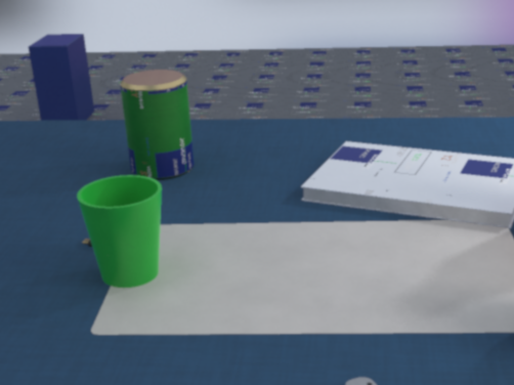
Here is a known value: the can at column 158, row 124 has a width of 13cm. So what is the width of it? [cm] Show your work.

True size = 13.0 cm, as given
There's nothing to calculate: the width is 13.0 cm.
